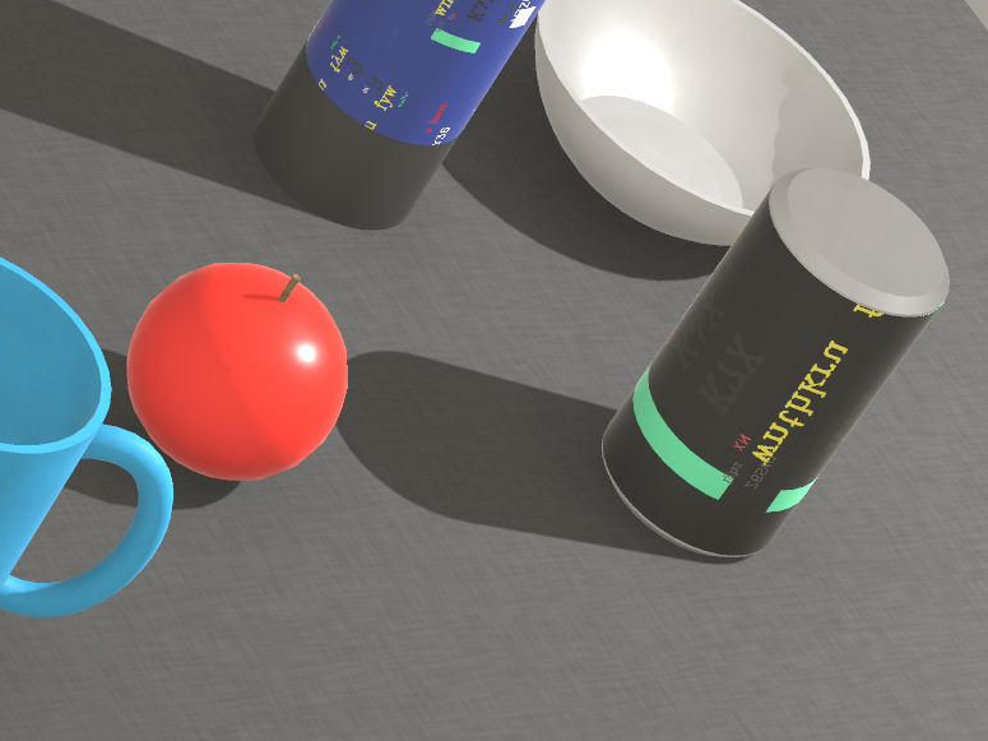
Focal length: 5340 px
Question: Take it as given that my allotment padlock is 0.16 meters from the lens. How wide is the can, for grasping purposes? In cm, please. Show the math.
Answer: Depth ≈ 171.7 cm
Edge pixels: (691, 306), (857, 420)
Apparent size = sqrt((857 - 691)^2 + (420 - 306)^2) = 201 px
Real size = depth * apparent size / focal length = 171.7 * 201 / 5340 = 6.5 cm
